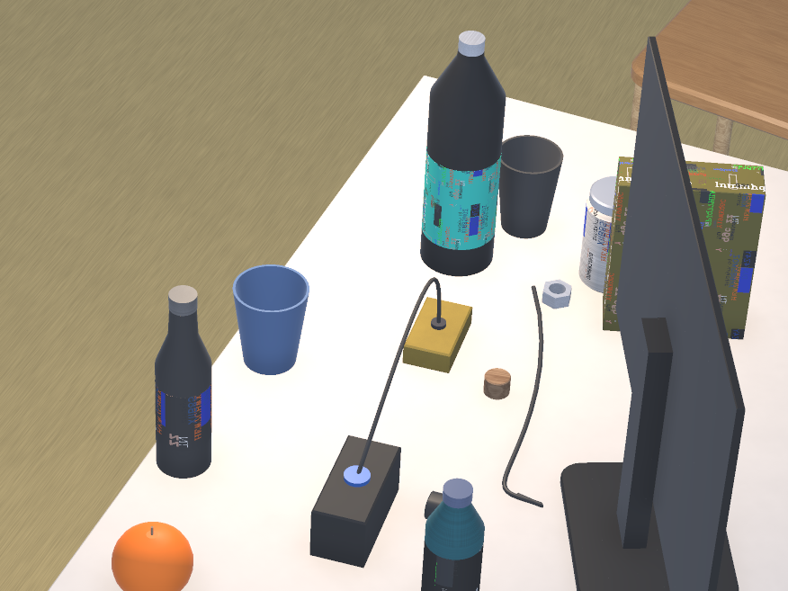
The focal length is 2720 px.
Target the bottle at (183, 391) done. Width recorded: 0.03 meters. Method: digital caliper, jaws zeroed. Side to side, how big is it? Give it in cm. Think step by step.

True size = 3.0 cm (given)
So the width is 3.0 cm.
